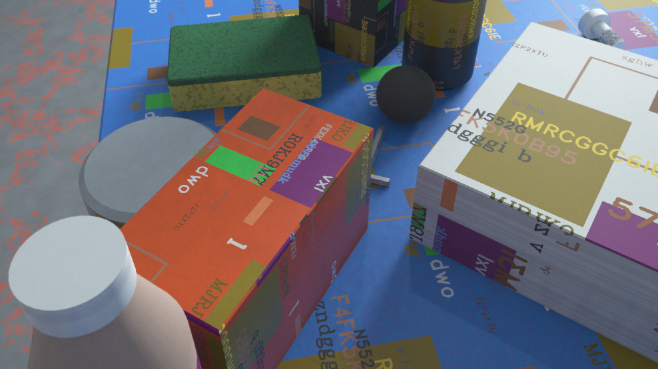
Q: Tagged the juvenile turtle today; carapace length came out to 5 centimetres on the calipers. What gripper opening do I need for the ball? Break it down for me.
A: Distance ≈ 41.1 cm
Edge pixels: (376, 94), (435, 94)
Size in pixels = 435 - 376 = 59 px
Focal length ≈ 630 px
True size = distance × size in pixels / focal length = 41.1 × 59 / 630 = 3.8 cm
